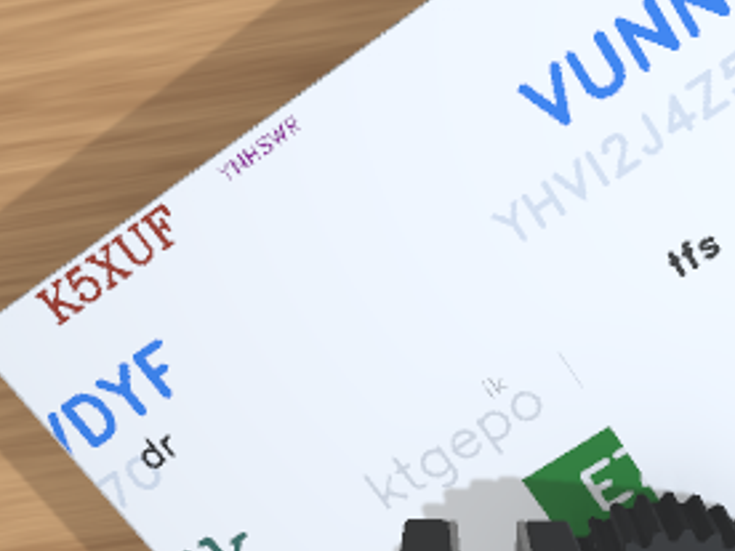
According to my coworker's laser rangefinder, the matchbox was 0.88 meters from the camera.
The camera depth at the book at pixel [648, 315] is 0.202 meters.
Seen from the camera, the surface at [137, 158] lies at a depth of 0.208 meters.
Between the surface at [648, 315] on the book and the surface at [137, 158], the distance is 0.093 meters.
